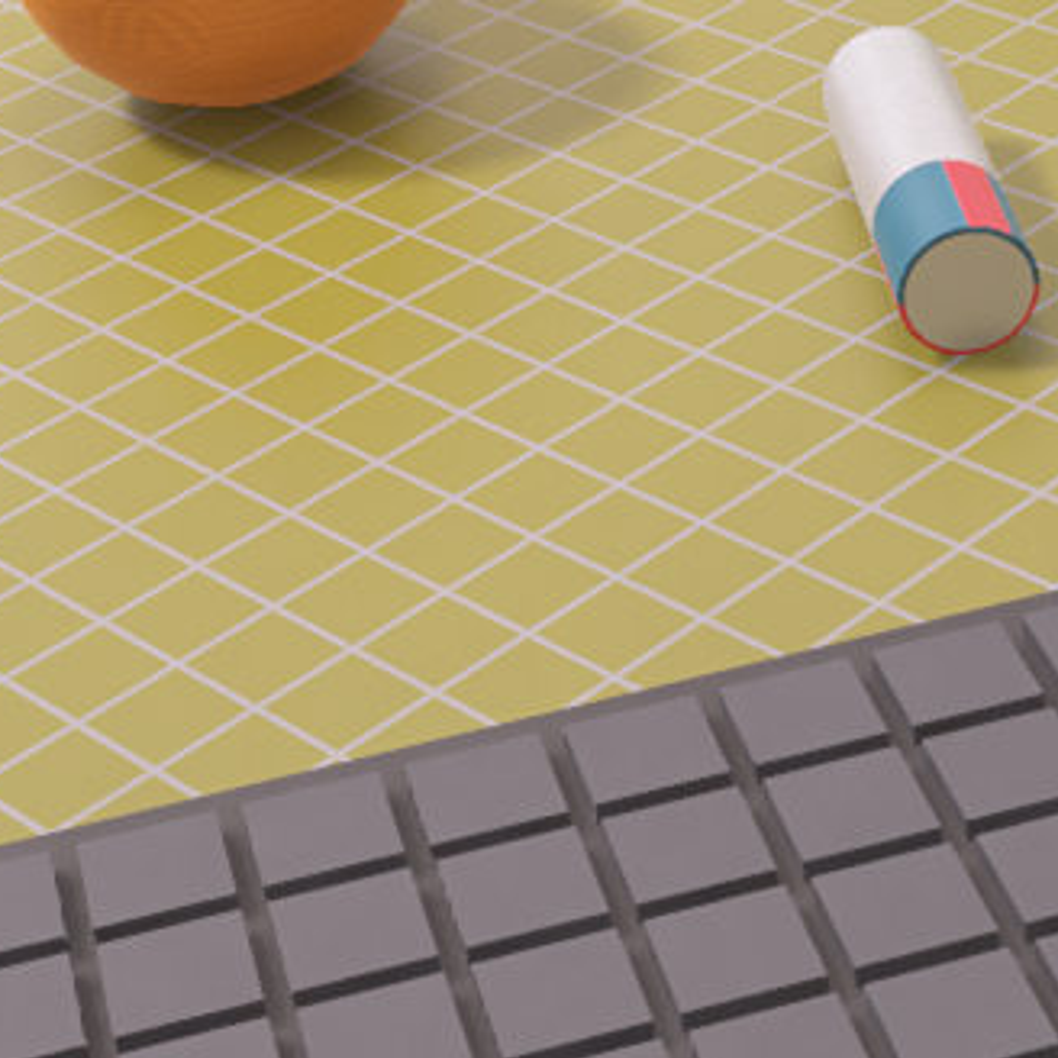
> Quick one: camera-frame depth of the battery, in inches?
Estimated at 18.4 in.
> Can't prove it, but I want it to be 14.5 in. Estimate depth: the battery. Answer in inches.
Close to 18.4 in.
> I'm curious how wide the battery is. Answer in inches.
roughly 0.8 in
